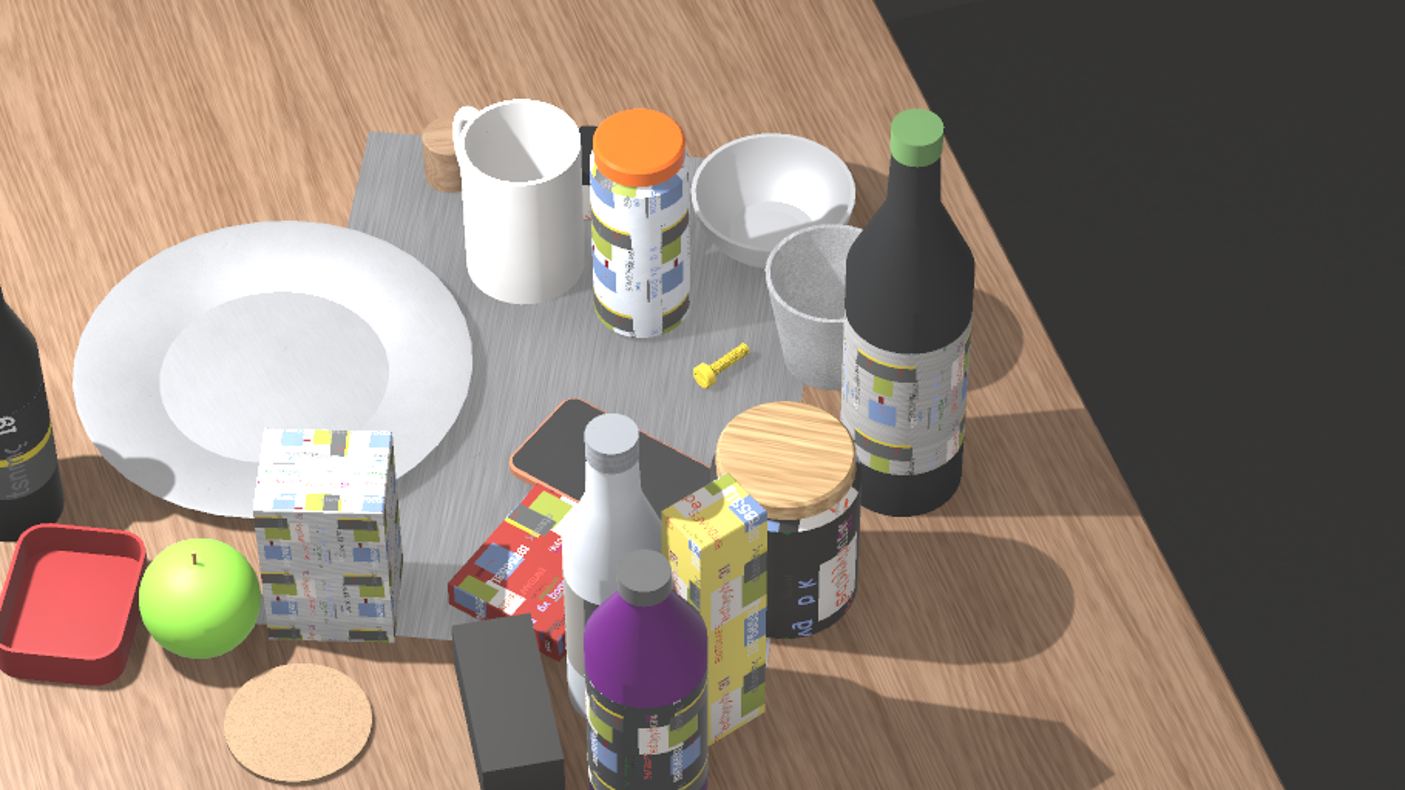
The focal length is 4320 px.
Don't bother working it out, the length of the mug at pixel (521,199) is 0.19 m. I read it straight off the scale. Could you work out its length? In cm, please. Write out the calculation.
Physical span ≈ 19.0 cm, as given
There's nothing to calculate: the length is 19.0 cm.
